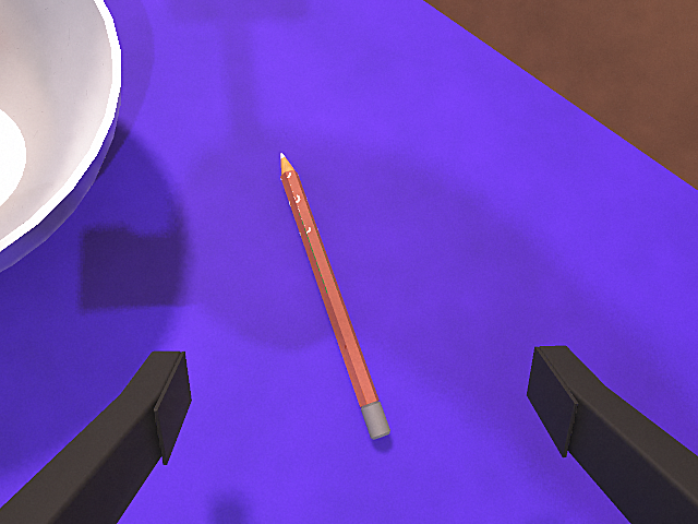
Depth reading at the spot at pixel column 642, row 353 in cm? Roughly 25.4 cm from the viewpoint.
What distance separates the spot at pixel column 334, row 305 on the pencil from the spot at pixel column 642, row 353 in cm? I get 15.7 cm.
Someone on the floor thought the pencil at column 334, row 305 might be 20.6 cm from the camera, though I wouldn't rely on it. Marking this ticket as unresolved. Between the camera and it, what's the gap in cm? Around 22.4 cm.
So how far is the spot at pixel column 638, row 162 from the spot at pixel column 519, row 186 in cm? I get 8.1 cm.
